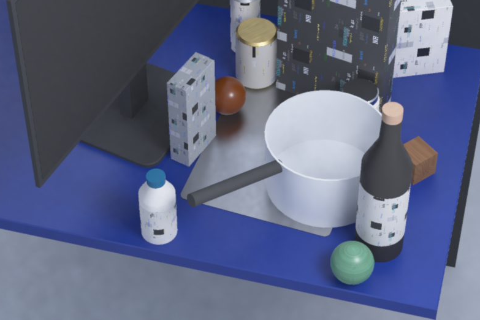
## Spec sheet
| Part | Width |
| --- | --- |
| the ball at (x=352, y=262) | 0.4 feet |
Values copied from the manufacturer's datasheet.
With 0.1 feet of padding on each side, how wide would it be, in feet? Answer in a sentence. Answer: Going by the figure you gave, it's 0.6 feet.
